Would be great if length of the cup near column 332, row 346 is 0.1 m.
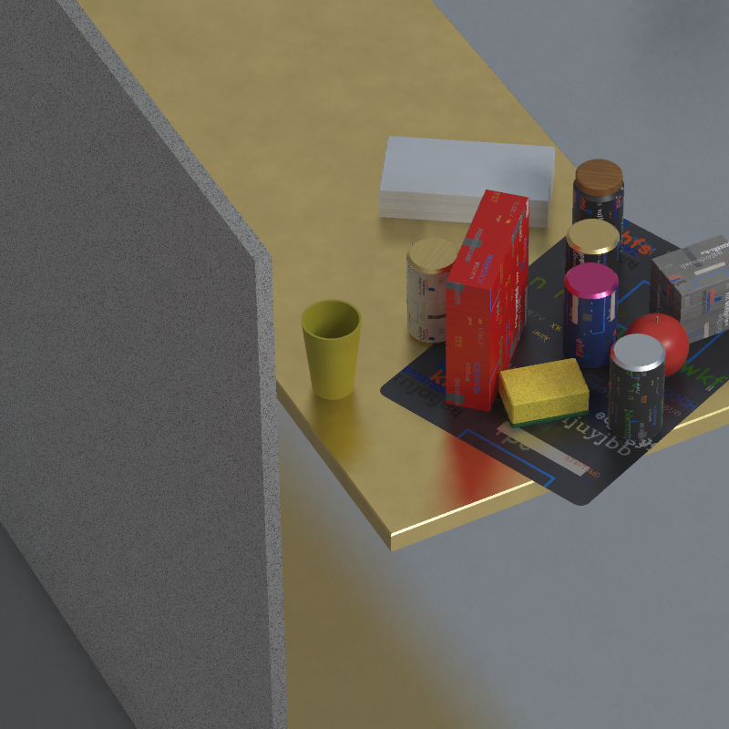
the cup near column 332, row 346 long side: 0.12 m
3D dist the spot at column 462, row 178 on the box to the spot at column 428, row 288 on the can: 0.27 m
